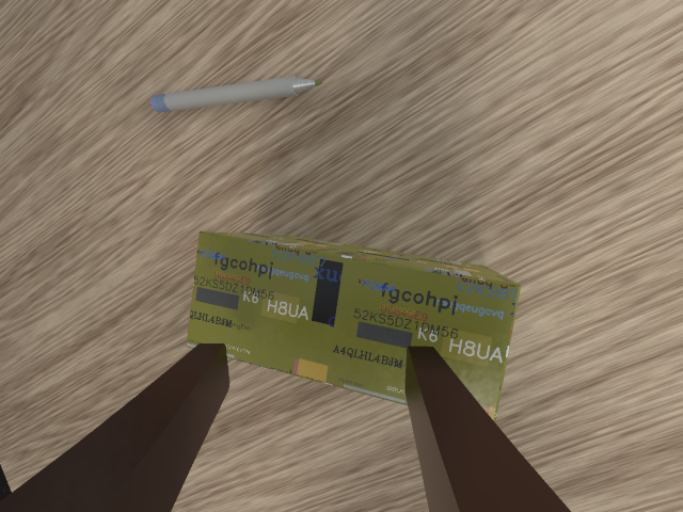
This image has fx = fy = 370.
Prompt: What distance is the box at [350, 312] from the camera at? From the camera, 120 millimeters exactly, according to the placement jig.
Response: 120 millimeters

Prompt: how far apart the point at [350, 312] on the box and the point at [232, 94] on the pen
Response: approx. 166 millimeters

